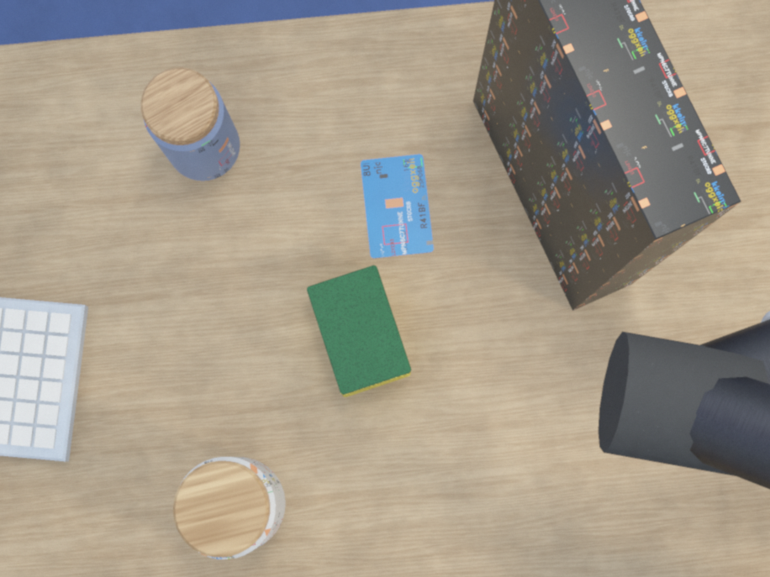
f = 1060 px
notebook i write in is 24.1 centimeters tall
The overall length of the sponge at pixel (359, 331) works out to 9.4 centimeters.
